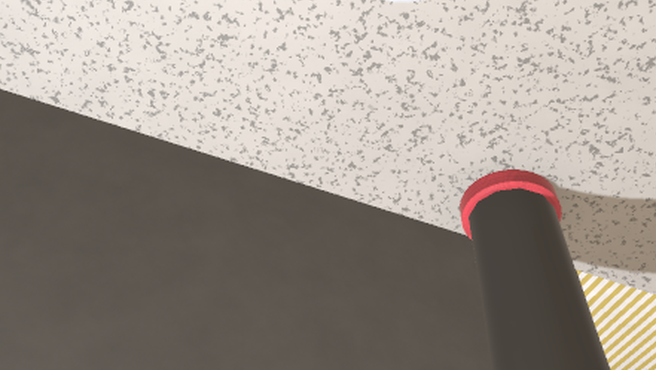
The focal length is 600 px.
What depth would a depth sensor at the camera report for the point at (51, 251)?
about 66.7 cm
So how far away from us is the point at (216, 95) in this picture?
about 52.5 cm
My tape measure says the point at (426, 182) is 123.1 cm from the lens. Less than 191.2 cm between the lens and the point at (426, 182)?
yes
